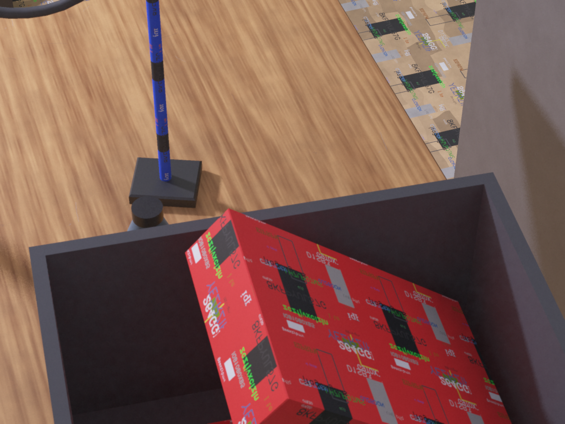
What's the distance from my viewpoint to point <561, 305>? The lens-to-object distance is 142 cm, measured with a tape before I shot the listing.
142 cm.
